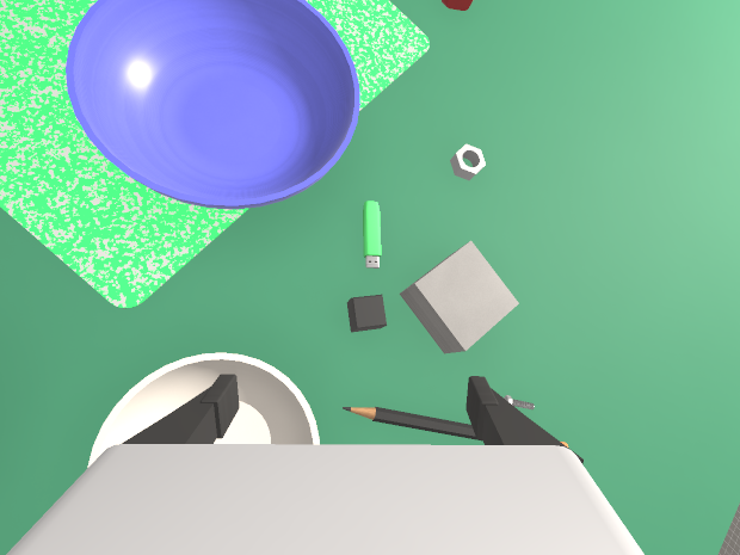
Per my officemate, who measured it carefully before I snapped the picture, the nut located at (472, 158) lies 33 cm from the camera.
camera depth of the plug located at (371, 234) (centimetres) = 29
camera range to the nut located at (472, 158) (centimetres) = 33
